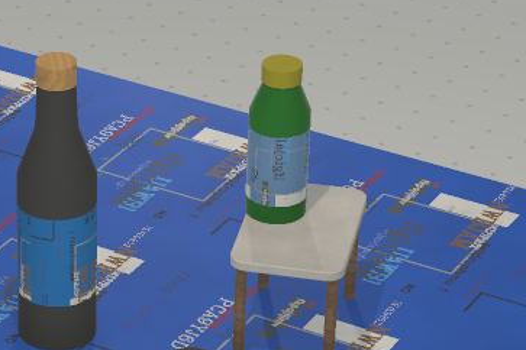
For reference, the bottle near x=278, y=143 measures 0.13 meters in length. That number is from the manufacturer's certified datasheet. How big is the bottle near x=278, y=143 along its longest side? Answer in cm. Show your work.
Actual span ≈ 13.0 cm (given)
Answer: 13.0 cm
